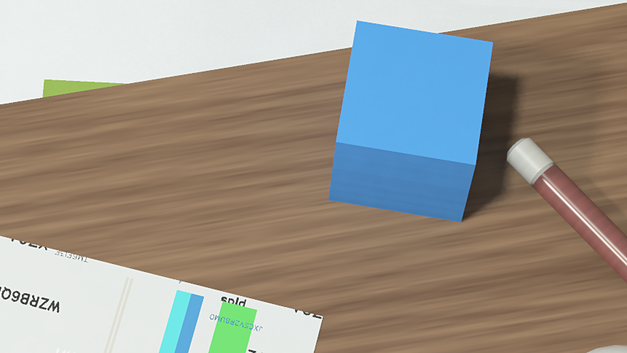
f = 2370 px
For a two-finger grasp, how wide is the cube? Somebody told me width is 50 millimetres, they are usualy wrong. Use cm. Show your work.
Depth ~ 55.3 cm
Edges: (342, 109), (479, 132)
Size in the image = sqrt((479 - 342)**2 + (132 - 109)**2) = 139 px
Actual size = depth * size in the image / focal length = 55.3 * 139 / 2370 = 3.2 cm
